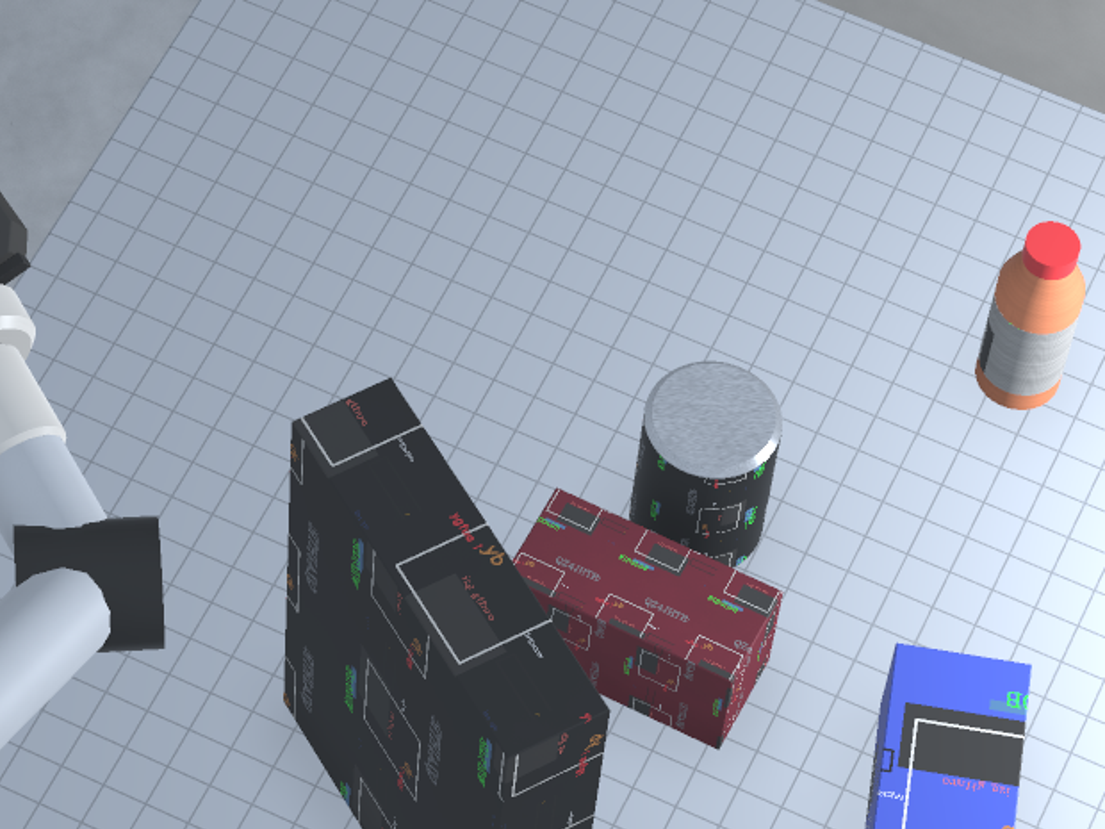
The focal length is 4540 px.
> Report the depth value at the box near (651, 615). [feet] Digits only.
7.8
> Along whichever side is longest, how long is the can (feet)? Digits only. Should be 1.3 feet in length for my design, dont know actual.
0.3
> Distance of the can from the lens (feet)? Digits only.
7.9
